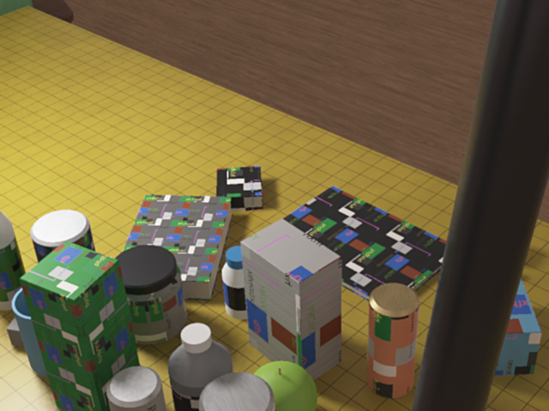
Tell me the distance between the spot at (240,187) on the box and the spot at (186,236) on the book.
roughly 14.2cm

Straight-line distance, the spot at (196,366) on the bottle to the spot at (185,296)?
roughly 25.9cm

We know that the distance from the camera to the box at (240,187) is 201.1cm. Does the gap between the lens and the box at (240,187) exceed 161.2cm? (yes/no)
yes

